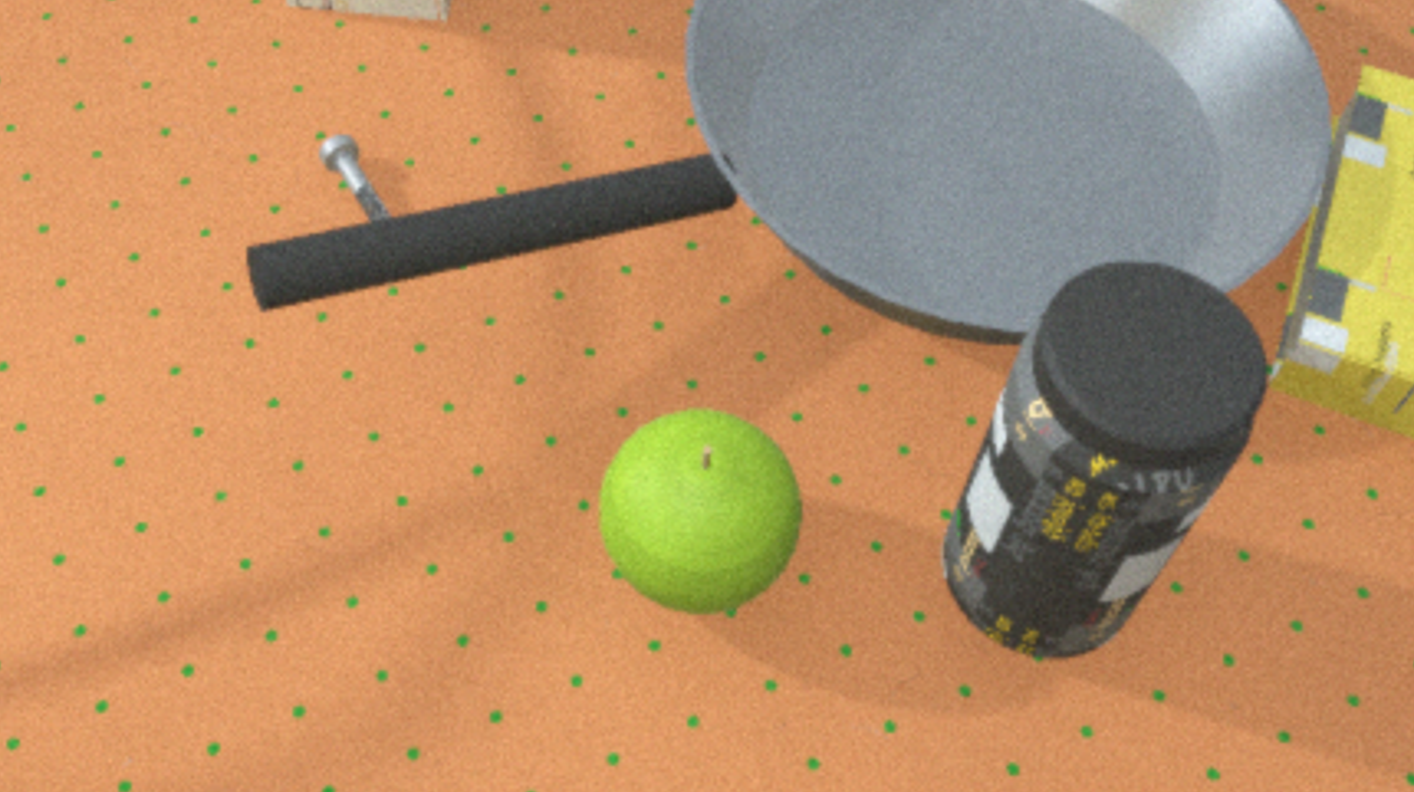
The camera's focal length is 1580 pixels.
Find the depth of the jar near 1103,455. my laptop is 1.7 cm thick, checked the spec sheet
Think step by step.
Real size ~ 6.0 cm
Edge pixels: (1001, 395), (1193, 523)
Size in the image = sqrt((1193 - 1001)**2 + (523 - 395)**2) = 231 px
Distance = focal length * real size / size in the image = 1580 * 6.0 / 231 = 41.0 cm
